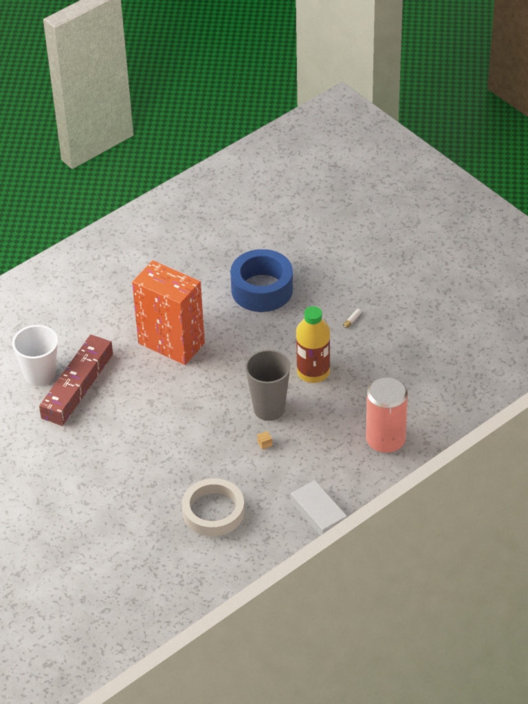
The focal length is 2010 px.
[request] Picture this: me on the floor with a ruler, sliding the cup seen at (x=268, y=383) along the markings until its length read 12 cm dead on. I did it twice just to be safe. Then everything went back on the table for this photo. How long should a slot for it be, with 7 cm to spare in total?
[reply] 19 cm
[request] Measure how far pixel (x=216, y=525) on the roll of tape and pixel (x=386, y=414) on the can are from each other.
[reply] ~33 cm
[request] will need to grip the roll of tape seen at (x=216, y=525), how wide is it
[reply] ~10 cm
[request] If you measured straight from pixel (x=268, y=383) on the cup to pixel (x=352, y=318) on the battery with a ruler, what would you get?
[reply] ~29 cm
